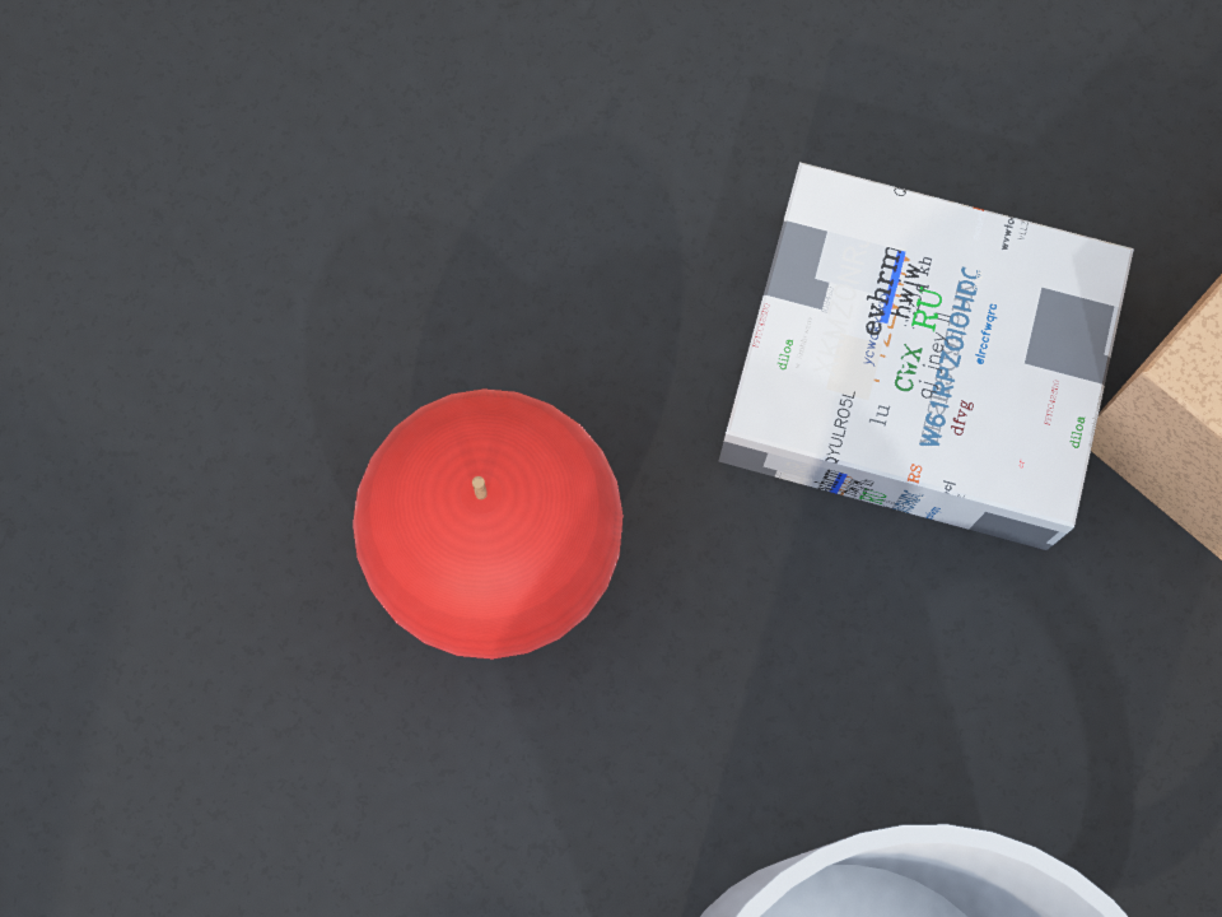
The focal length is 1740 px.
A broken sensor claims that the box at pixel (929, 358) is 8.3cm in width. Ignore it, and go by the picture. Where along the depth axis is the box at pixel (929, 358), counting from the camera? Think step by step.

True size ≈ 8.3 cm
Edge pixels: (759, 311), (1100, 402)
Size in pixels = √((1100 − 759)² + (402 − 311)²) = 353 px
Depth = focal length × true size / size in pixels = 1740 × 8.3 / 353 = 40.9 cm
